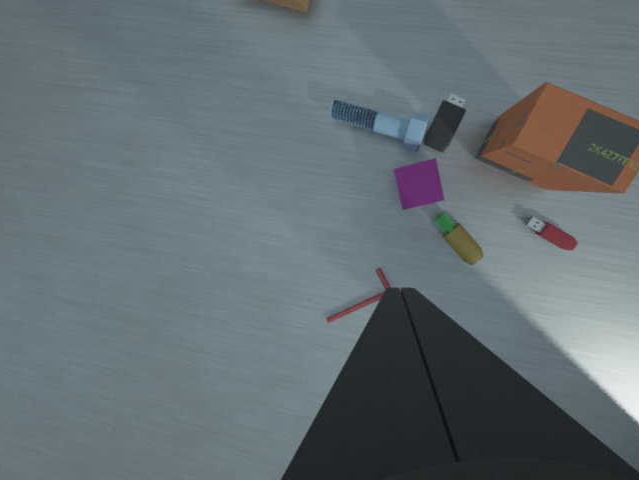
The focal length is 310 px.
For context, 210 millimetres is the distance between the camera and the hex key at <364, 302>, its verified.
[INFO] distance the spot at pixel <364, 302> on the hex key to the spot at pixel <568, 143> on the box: 144 millimetres
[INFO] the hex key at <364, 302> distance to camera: 210 millimetres
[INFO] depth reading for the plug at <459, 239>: 181 millimetres
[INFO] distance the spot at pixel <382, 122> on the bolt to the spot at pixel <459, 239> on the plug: 83 millimetres
